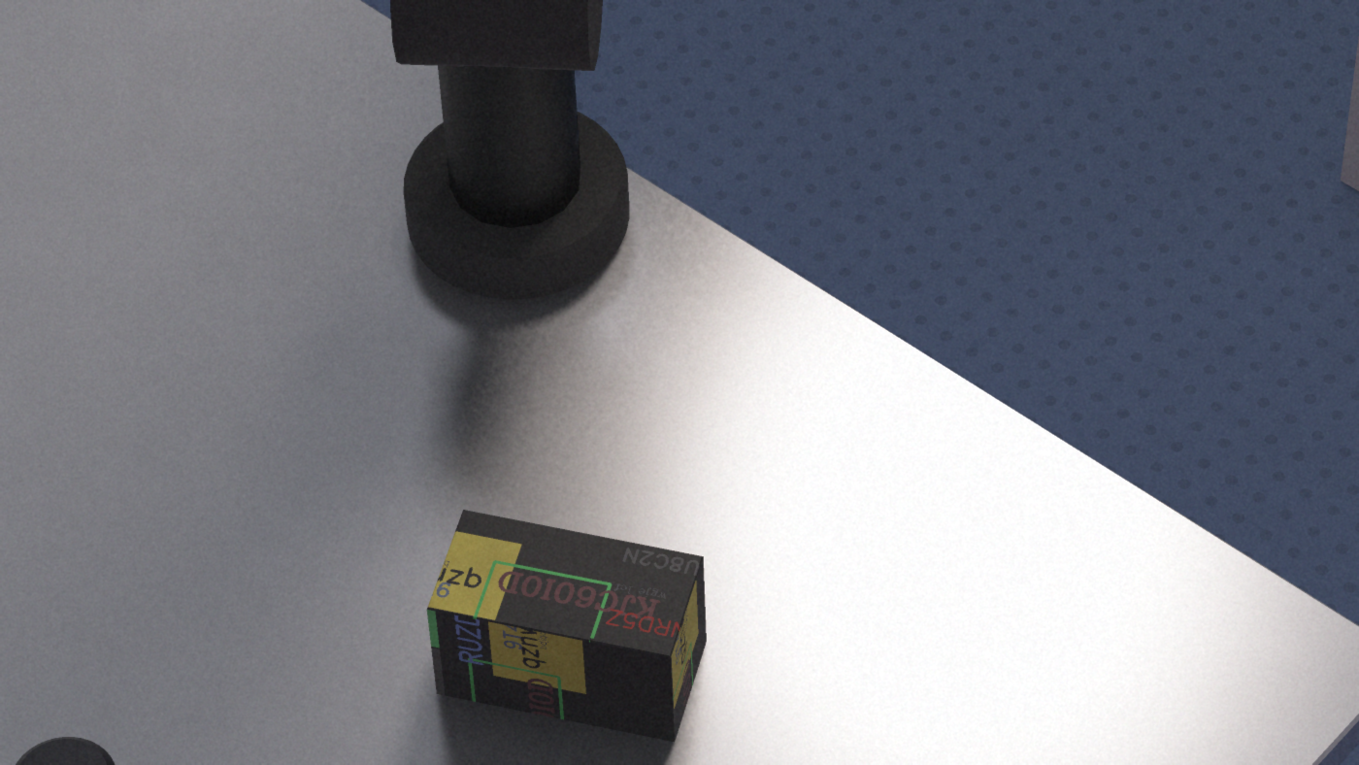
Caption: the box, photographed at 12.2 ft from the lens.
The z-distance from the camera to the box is 12.2 ft.
